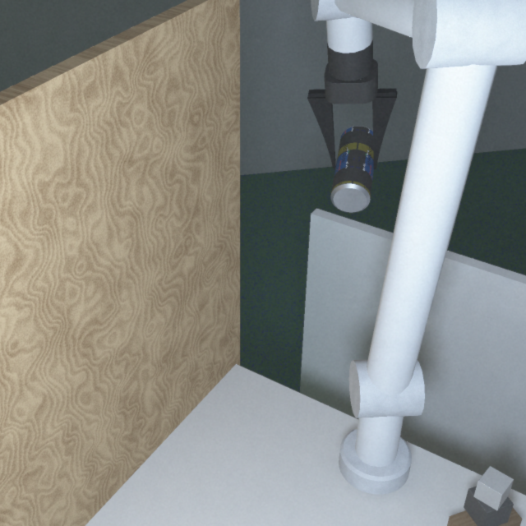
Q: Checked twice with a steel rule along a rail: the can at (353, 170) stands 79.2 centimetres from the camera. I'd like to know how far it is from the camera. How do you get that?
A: Distance from the camera ≈ 79.2 cm (your figure)
There's nothing to calculate: the depth is 79.2 cm.
